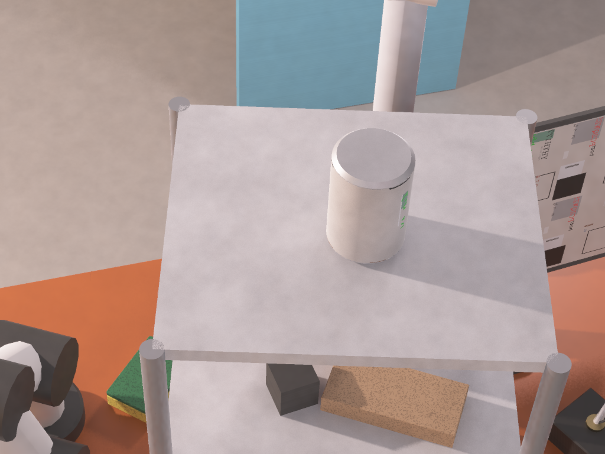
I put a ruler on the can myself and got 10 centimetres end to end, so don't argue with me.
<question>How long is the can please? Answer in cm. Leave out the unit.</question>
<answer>10</answer>
